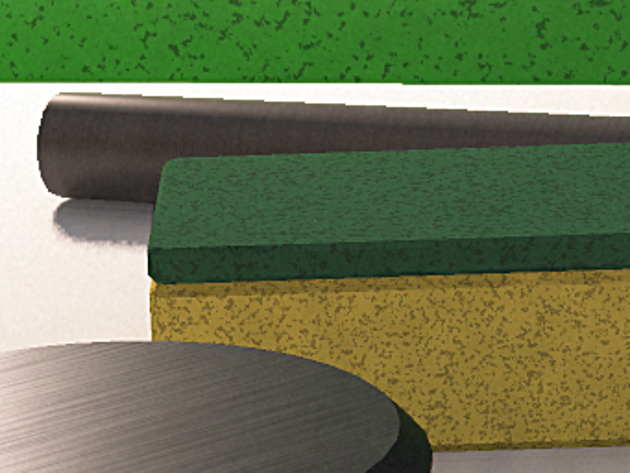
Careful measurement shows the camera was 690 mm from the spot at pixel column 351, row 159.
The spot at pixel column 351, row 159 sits 690 mm from the camera.
